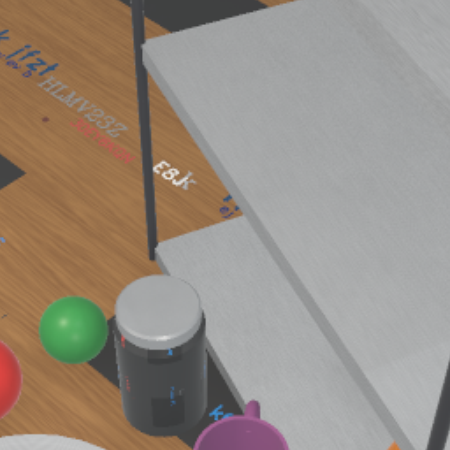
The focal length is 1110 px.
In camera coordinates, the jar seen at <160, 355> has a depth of 81 cm.
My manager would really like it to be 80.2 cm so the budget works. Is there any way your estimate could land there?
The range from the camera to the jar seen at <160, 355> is 81 cm.
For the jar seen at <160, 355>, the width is 6.5 cm.
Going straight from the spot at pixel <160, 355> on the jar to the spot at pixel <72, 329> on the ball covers 12 cm.
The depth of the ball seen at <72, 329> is 89.8 cm.
